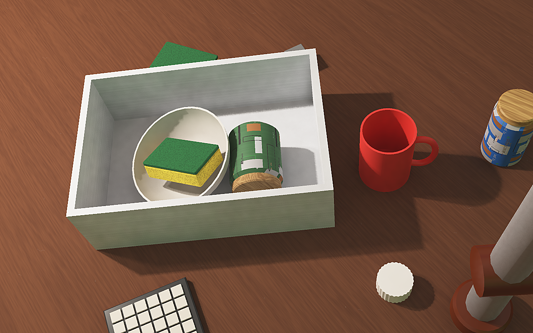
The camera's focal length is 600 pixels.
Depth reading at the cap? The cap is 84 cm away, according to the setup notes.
Using the given value, 84 cm.
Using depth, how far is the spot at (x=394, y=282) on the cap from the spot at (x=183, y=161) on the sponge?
I get 36.4 cm.
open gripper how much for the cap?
5 cm wide.
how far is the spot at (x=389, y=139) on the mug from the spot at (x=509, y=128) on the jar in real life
I get 18 cm.
